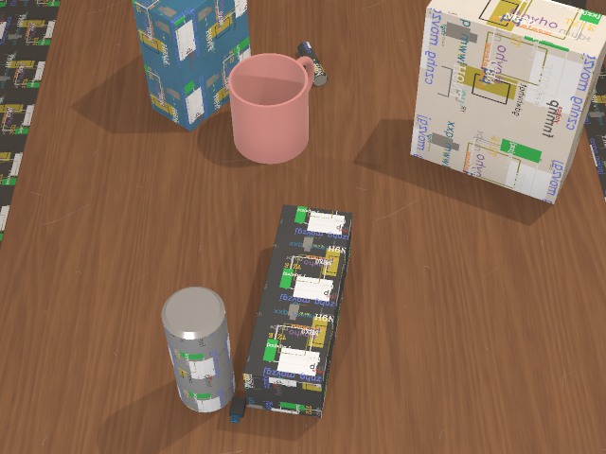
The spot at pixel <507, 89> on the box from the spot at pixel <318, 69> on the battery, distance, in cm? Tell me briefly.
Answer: Somewhere around 27.9 centimeters.
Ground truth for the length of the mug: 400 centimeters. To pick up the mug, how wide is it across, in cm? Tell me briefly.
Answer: Around 8.4 centimeters across.
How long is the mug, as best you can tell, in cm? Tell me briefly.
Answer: About 12.3 centimeters, going by the photo. Is 400 centimeters a typo?
